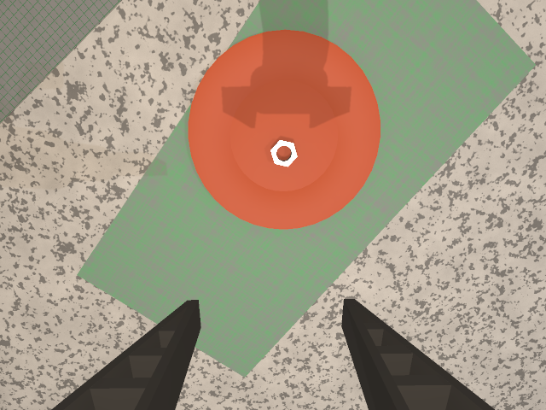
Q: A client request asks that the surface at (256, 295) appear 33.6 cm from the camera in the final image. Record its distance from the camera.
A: 43.1 cm
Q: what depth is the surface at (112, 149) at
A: 37.2 cm
